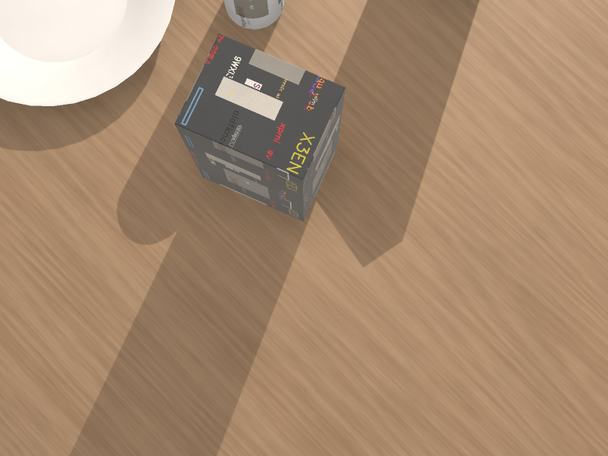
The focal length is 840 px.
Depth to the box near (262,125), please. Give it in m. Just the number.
0.571
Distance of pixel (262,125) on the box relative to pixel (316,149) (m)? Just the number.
0.04
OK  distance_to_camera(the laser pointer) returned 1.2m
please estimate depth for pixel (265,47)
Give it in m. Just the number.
0.75
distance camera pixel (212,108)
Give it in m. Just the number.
0.573
